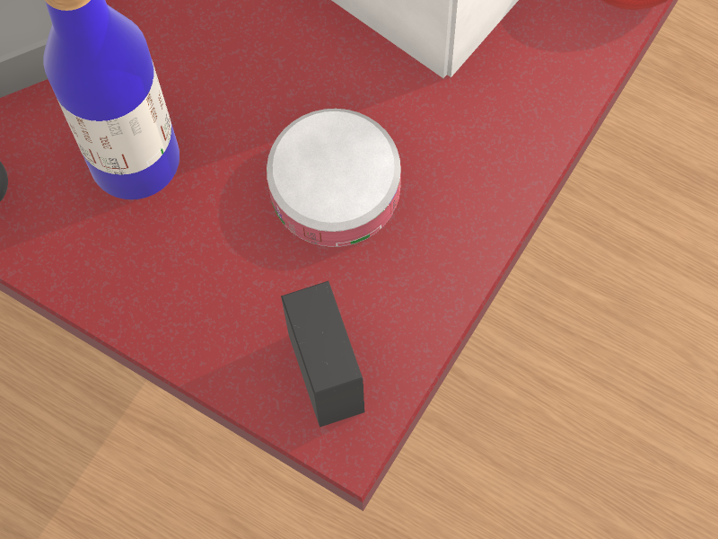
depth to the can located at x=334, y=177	928 mm
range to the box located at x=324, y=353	845 mm
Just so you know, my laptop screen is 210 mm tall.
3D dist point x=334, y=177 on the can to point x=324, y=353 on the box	135 mm
